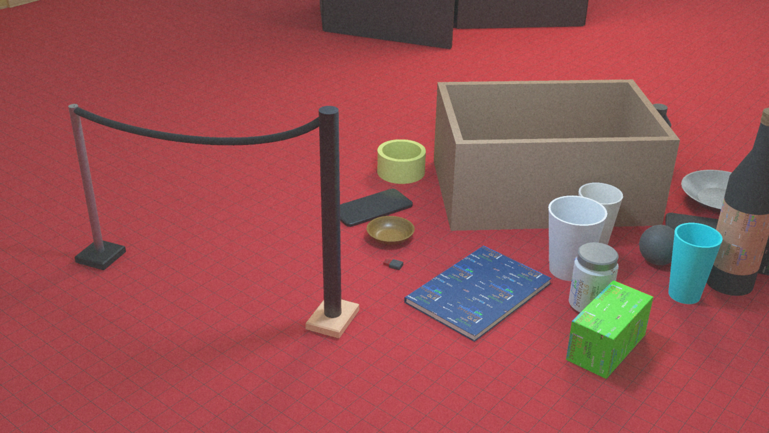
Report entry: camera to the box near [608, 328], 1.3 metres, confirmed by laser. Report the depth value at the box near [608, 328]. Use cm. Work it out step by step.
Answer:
Distance from the camera ≈ 130.0 cm (as stated)
Answer: 130.0 cm
